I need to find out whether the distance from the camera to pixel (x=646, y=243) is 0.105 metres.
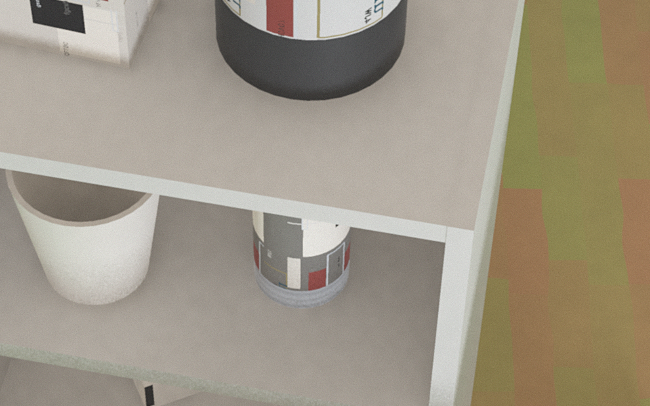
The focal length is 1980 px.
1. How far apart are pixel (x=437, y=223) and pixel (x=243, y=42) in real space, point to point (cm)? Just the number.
12
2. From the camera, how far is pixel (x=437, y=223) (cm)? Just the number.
85.1
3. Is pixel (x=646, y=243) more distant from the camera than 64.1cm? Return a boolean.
True
